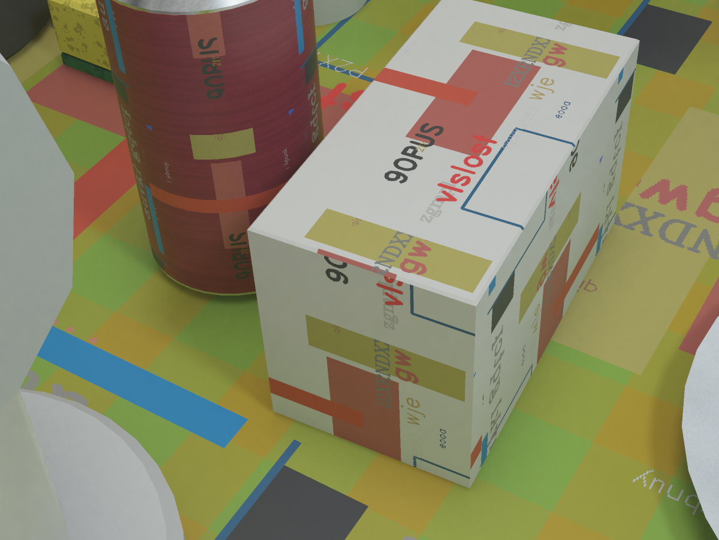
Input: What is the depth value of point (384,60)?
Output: About 53 centimetres.
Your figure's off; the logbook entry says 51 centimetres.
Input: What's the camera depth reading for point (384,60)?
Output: 51 centimetres, as you mentioned.
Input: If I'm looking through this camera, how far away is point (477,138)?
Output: That's 35 centimetres.
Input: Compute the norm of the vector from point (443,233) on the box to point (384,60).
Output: 21 centimetres
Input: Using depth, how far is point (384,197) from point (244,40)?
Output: 6 centimetres
